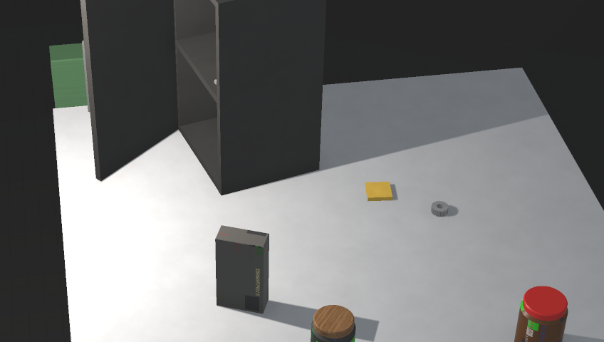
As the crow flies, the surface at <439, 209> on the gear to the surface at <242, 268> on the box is 0.5m.
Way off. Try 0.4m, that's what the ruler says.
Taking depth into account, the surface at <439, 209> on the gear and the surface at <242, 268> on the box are 0.4m apart.
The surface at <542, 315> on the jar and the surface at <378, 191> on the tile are 0.4m apart.
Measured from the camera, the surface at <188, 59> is 2.2m away.
